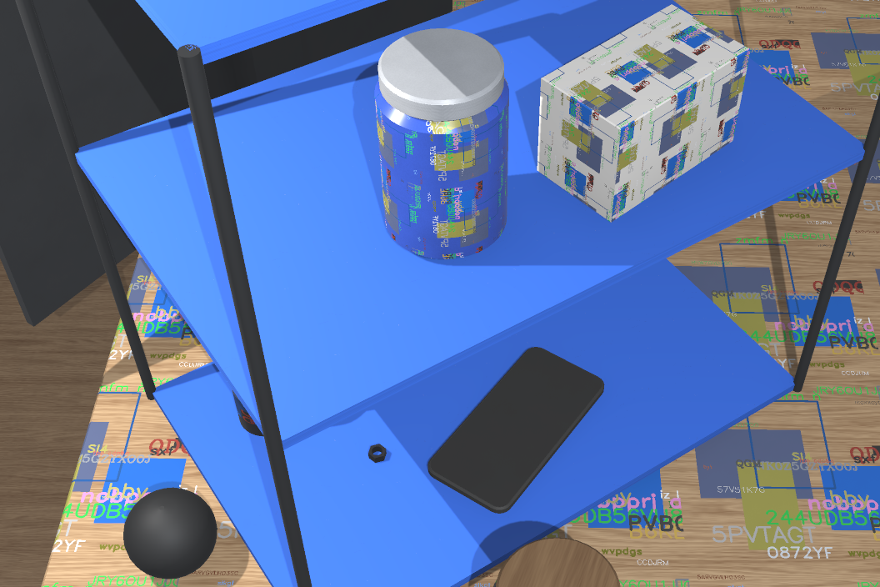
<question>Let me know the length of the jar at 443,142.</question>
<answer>13.9 cm</answer>
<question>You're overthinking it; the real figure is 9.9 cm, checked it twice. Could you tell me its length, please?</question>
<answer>9.9 cm</answer>
